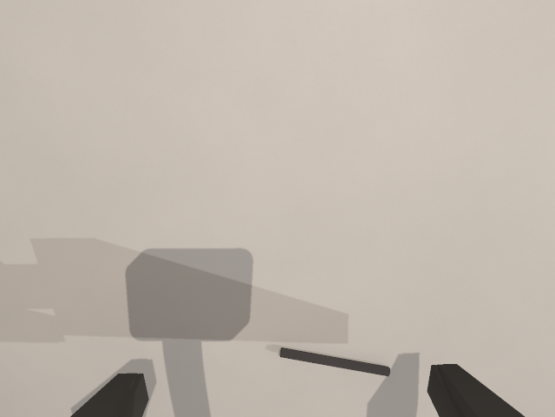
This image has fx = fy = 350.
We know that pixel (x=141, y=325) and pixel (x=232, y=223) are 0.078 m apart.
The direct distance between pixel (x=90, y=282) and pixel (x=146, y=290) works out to 0.028 m.
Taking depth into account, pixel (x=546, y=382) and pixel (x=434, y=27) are 0.196 m apart.
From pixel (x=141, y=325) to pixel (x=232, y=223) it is 0.078 m.
